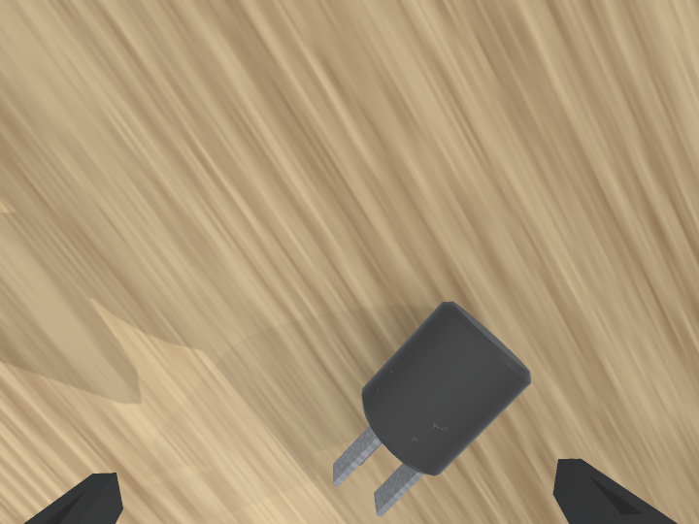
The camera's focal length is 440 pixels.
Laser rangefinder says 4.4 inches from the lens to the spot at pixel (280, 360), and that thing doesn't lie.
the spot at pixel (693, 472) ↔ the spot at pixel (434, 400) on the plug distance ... 3.7 inches
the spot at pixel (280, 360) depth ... 4.4 inches
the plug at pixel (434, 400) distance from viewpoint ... 3.5 inches
